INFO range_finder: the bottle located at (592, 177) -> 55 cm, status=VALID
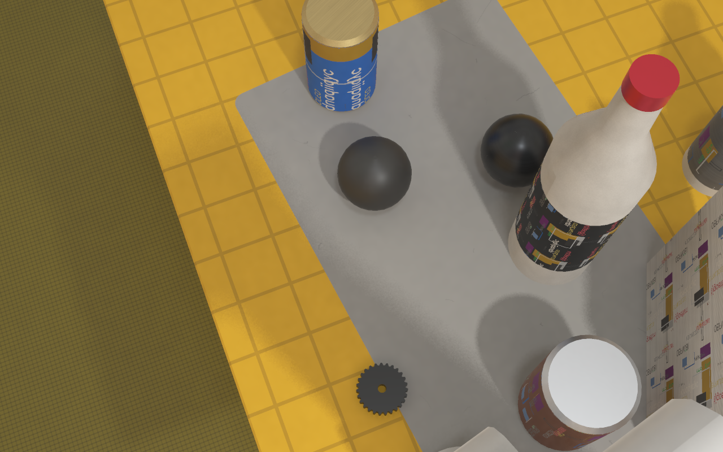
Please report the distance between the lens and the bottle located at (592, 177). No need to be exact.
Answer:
55 cm
